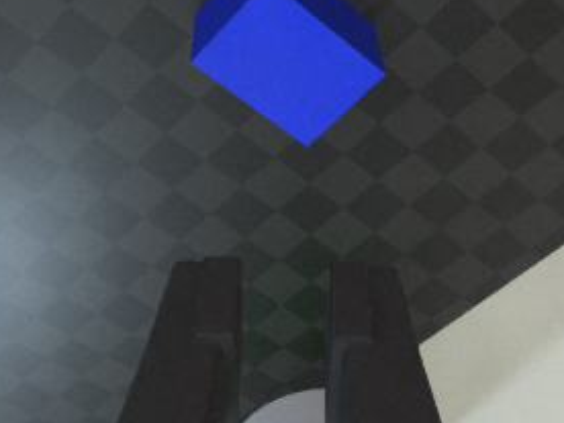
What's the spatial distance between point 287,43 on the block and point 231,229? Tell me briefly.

Between point 287,43 on the block and point 231,229, the distance is 71 millimetres.

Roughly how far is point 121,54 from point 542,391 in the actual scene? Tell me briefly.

Measured point to point, point 121,54 and point 542,391 are 172 millimetres apart.

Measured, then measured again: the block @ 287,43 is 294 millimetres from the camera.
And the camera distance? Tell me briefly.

The camera is separated from the block @ 287,43 by 294 millimetres.

